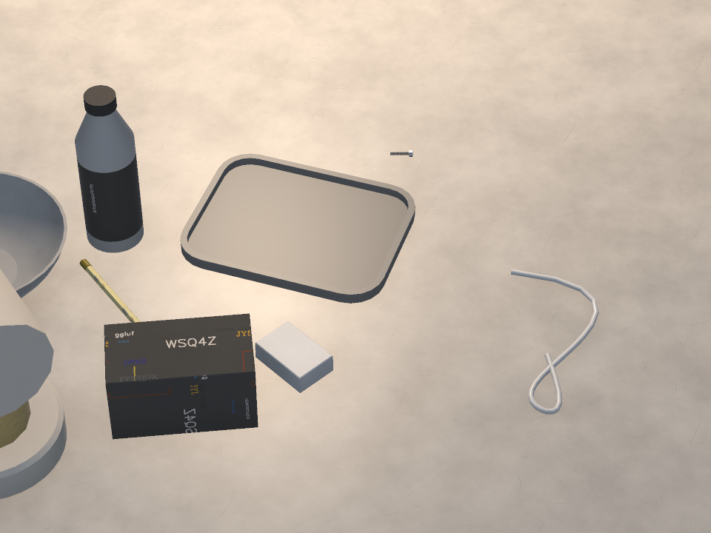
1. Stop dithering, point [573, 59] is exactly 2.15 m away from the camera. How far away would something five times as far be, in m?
10.75 m
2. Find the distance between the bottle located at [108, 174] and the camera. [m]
about 1.86 m
